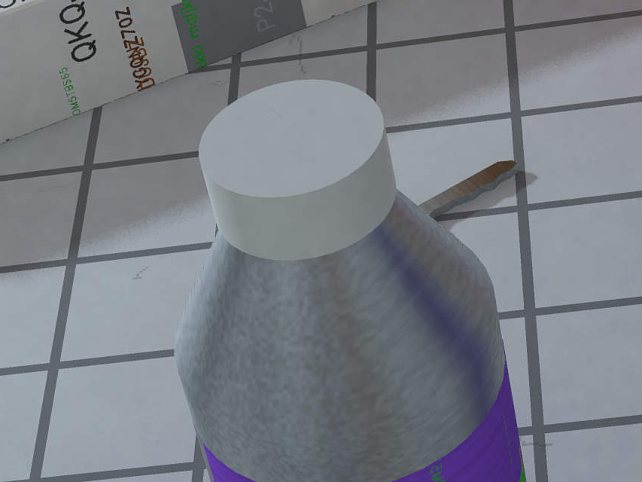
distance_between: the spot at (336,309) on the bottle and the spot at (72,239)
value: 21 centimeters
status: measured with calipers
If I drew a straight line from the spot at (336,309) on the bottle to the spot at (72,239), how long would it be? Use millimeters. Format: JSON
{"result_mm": 210}
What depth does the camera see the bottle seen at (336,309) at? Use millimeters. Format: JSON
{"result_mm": 344}
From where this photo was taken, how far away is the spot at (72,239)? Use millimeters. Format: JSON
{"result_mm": 544}
